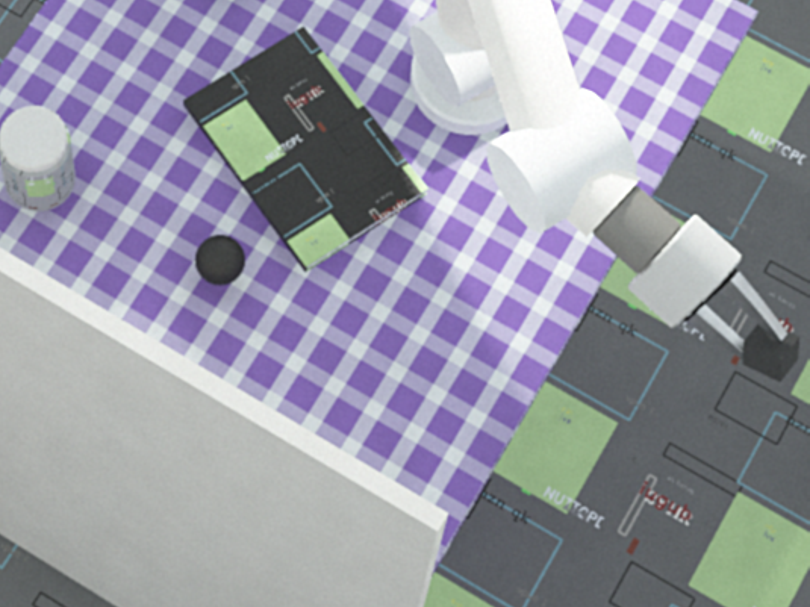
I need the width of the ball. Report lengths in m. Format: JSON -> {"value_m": 0.05}
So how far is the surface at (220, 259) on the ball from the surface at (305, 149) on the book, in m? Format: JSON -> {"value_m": 0.18}
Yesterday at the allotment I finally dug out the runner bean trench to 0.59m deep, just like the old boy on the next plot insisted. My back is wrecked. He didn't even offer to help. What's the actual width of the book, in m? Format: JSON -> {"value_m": 0.17}
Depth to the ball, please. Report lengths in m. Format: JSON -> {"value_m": 2.96}
